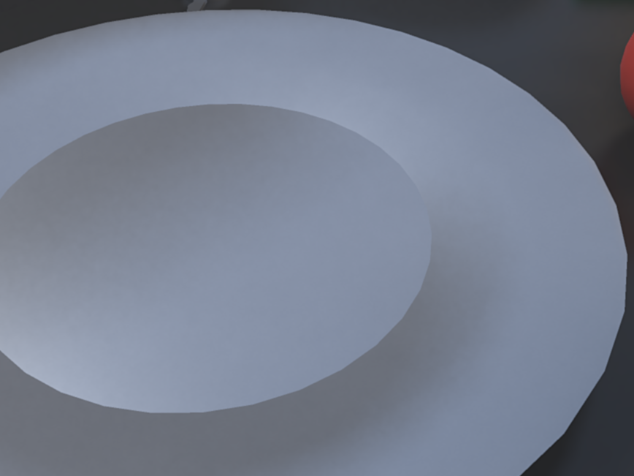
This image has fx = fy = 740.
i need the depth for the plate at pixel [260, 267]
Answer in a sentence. Seen from the camera, the plate at pixel [260, 267] lies at a depth of 22.3 cm.
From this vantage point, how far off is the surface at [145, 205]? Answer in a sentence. The range from the camera to the surface at [145, 205] is 24.5 cm.
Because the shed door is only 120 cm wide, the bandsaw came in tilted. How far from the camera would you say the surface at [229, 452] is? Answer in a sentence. The surface at [229, 452] is at a depth of 17.1 cm.
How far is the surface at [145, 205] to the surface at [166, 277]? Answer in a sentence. The 3D distance between the surface at [145, 205] and the surface at [166, 277] comes to 3.6 cm.
